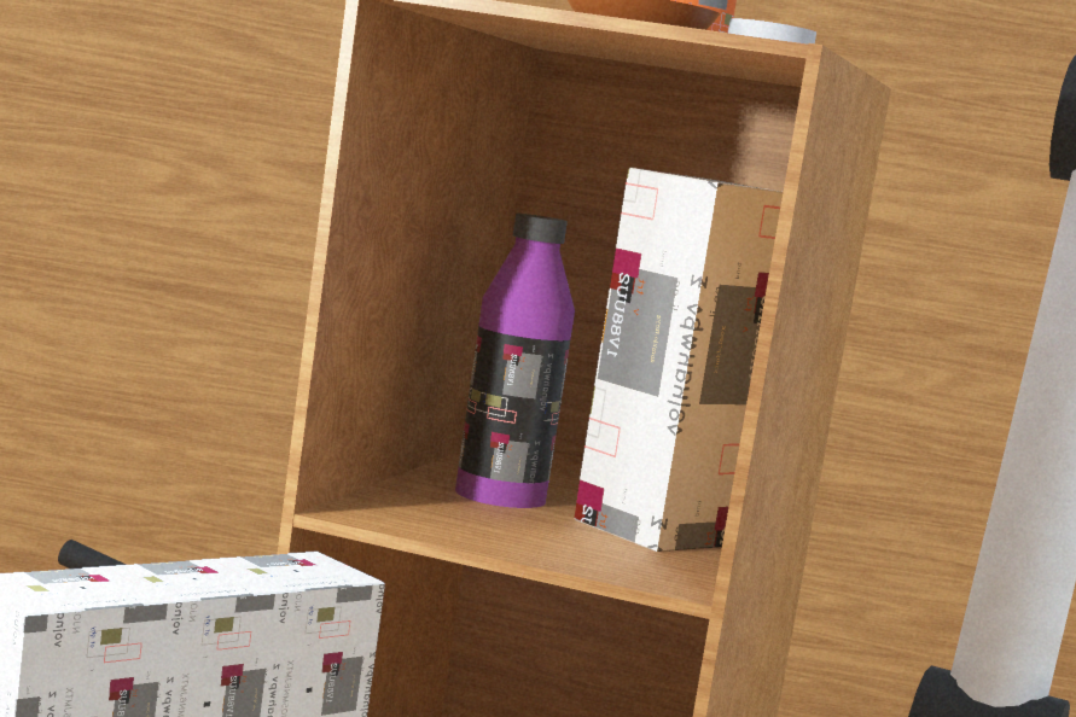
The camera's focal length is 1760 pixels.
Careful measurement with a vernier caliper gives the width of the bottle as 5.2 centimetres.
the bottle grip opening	5.2 centimetres
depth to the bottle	99.9 centimetres
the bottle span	16.6 centimetres
